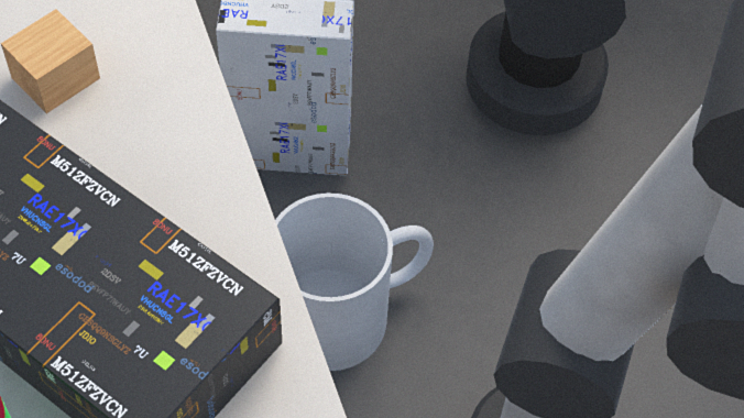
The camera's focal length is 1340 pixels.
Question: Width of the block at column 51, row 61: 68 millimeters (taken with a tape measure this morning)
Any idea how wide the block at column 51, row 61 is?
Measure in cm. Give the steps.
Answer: True size = 6.8 cm (given)
Answer: 6.8 cm
